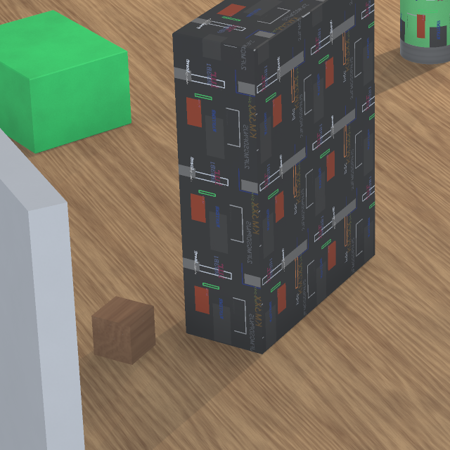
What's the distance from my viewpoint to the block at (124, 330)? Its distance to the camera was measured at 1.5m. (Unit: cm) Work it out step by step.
Distance from the camera ≈ 150.0 cm, as given
No estimate is needed, so the answer is 150.0 cm.
